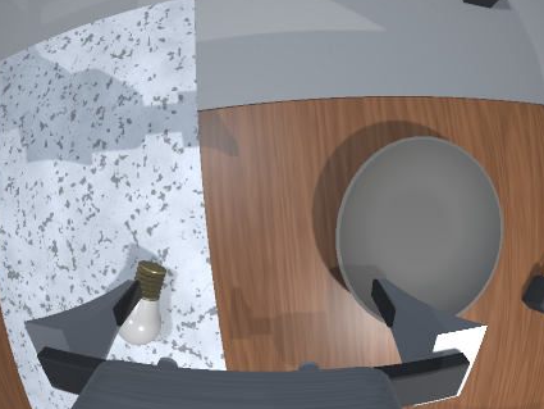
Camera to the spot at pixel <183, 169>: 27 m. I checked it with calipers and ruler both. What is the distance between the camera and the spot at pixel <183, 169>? About 27 centimeters, going by the photo. Is 27 m a typo?
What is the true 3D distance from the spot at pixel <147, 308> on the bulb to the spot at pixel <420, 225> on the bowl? I get 24 centimeters.
